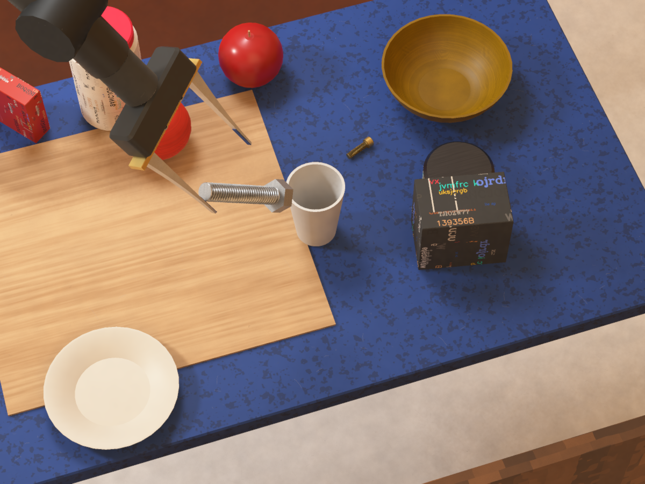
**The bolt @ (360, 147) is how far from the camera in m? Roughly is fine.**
1.9 m

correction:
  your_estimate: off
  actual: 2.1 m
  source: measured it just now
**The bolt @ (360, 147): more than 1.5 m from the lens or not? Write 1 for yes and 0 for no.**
1

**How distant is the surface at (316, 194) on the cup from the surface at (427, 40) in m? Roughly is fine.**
0.3 m

